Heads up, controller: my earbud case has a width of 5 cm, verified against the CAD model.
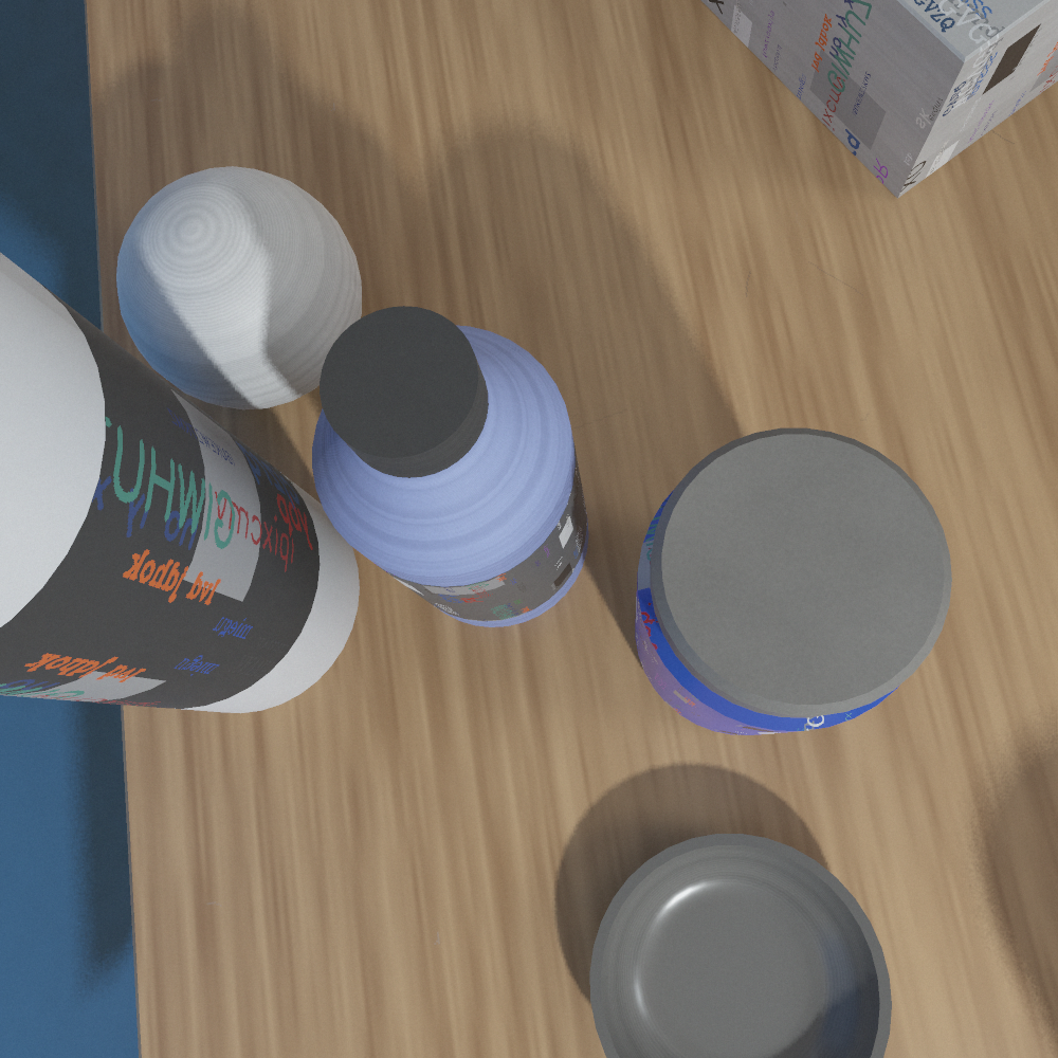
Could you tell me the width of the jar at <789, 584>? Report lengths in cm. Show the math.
Distance ≈ 18.7 cm
Endpoints: (637, 581), (951, 581)
Apparent size = 951 − 637 = 314 px
Focal length ≈ 930 px
Actual size = distance × apparent size / focal length = 18.7 × 314 / 930 = 6.3 cm
